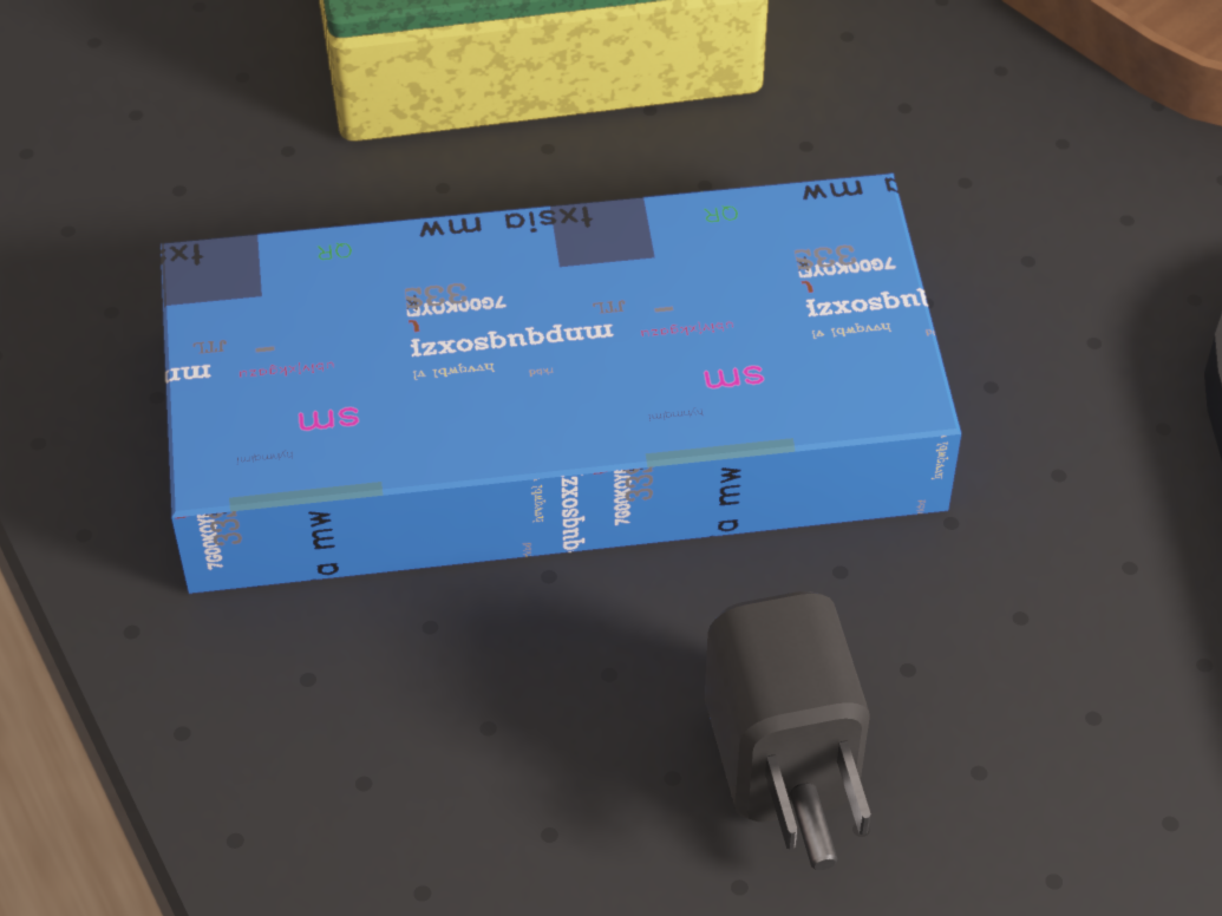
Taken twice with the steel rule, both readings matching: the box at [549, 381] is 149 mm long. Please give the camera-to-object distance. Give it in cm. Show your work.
Real size: about 14.9 cm (from the question)
Endpoints: (168, 419), (935, 335)
Size in the image = sqrt((935 - 168)^2 + (419 - 335)^2) = 772 px
Focal length: about 2680 px
Depth = focal length * real size / size in the image = 2680 * 14.9 / 772 = 51.7 cm
